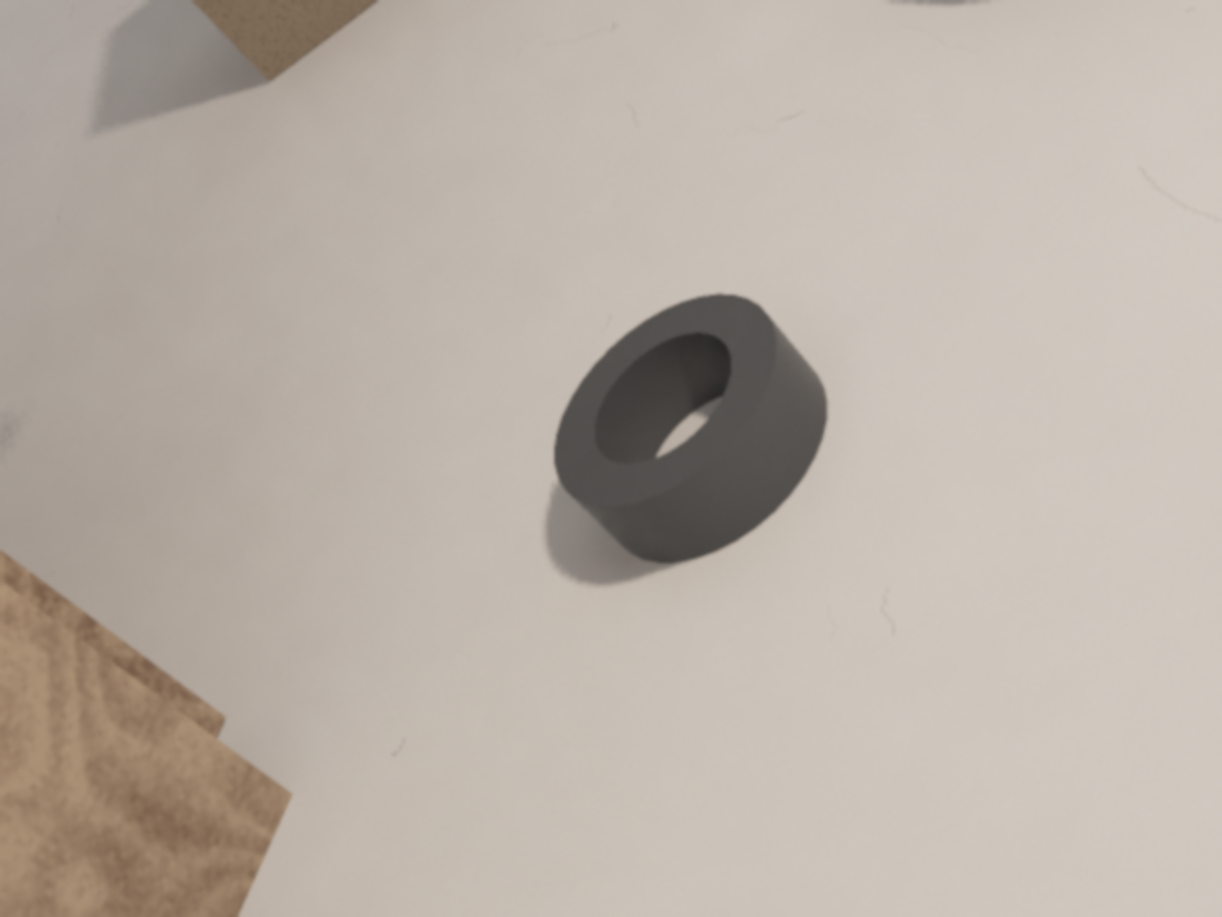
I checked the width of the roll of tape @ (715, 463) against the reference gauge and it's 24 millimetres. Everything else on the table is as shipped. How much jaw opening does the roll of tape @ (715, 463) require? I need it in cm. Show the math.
Real span ≈ 2.4 cm (as stated)
So the width is 2.4 cm.
